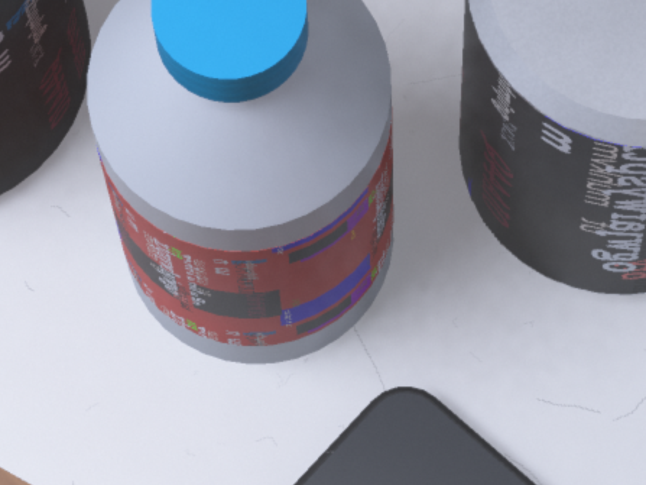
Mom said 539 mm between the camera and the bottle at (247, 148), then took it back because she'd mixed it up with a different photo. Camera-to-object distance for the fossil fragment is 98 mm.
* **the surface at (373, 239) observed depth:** 743 mm
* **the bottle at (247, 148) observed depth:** 675 mm
